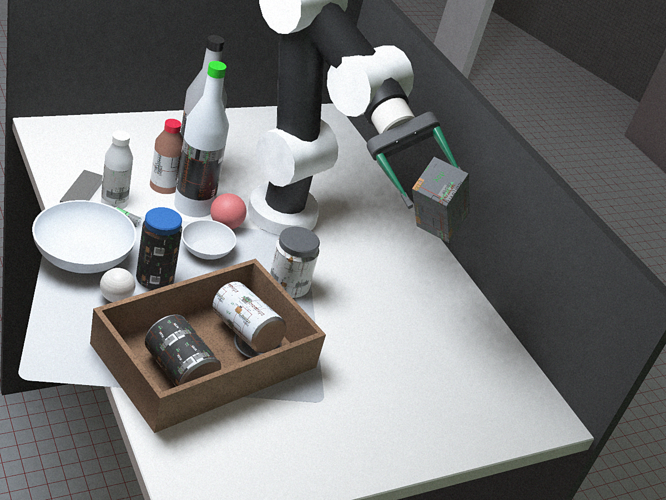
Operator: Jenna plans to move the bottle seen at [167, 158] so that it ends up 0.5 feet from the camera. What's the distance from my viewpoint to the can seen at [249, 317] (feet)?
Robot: 5 feet
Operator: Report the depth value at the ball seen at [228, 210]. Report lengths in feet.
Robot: 5.8 feet
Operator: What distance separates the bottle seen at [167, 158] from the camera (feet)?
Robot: 5.9 feet
